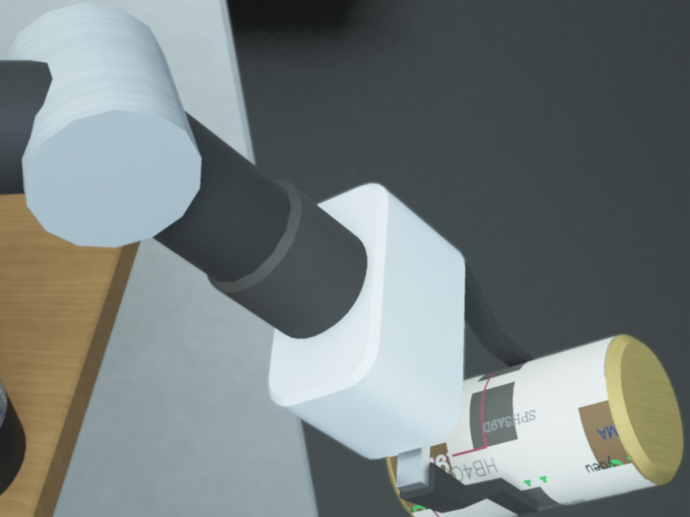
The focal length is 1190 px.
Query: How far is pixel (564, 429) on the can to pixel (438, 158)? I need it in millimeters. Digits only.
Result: 1745
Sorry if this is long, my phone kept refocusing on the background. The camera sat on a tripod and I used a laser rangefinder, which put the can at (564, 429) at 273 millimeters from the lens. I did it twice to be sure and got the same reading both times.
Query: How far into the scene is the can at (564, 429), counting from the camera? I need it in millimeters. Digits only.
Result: 273
